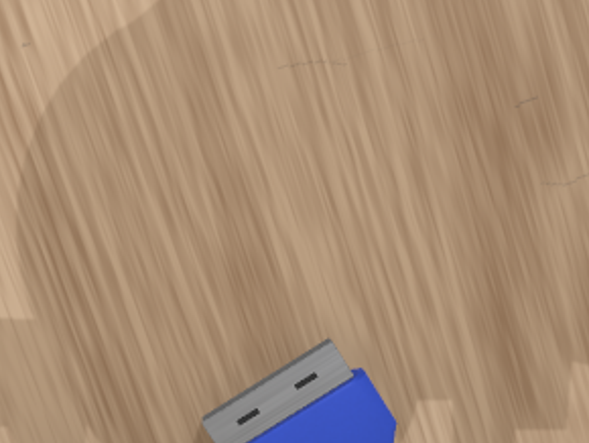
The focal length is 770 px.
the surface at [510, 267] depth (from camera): 166 mm
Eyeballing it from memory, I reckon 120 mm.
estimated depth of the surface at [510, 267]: 166 mm
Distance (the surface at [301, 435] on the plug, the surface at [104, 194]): 64 mm
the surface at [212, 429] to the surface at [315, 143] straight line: 62 mm
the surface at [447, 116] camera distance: 163 mm
